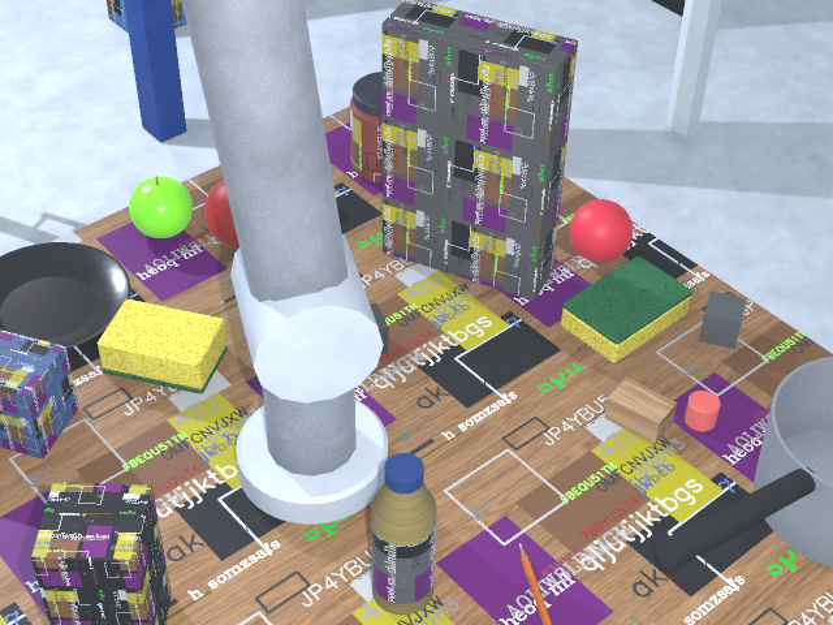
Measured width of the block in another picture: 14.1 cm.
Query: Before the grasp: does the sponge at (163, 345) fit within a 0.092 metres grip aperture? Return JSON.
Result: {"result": true}
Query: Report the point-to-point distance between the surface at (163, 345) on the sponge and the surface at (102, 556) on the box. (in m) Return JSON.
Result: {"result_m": 0.336}
